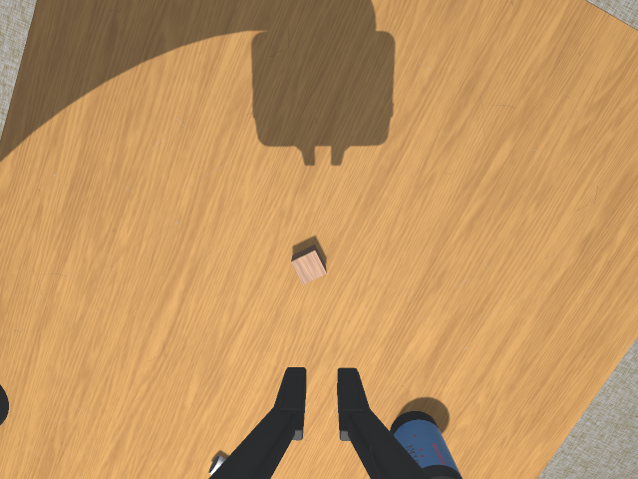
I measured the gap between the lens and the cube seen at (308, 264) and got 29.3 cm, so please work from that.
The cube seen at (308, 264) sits 29.3 cm from the camera.
